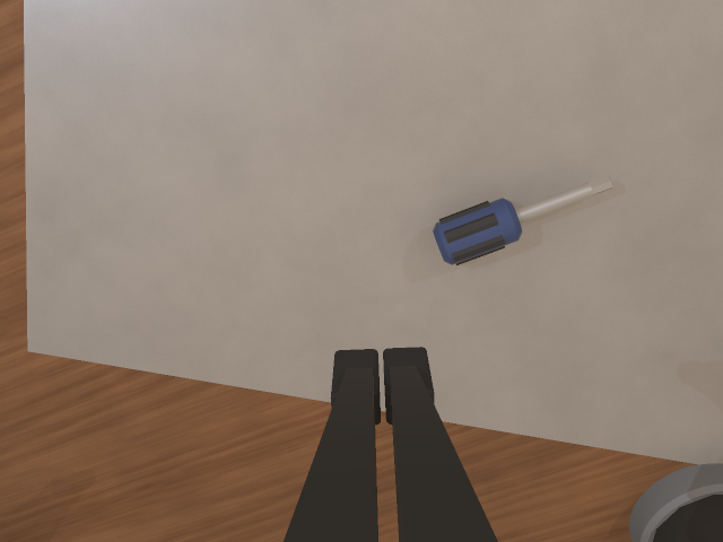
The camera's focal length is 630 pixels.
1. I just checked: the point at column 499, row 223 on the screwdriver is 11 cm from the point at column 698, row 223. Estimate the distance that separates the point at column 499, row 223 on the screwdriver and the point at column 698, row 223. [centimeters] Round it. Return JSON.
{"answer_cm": 11}
